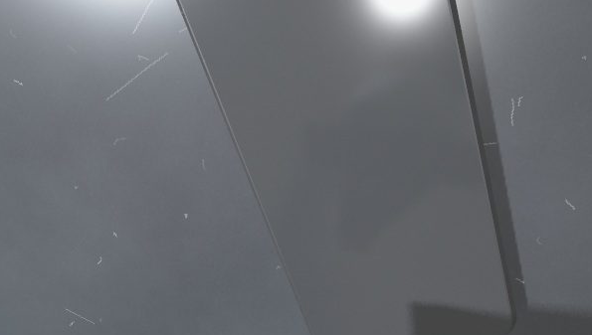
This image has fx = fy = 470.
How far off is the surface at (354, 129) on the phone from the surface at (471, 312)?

0.071 m

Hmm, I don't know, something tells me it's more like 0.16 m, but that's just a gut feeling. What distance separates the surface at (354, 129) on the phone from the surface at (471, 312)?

0.071 m

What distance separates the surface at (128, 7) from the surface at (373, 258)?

0.104 m

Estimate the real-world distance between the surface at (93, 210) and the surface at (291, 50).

0.098 m

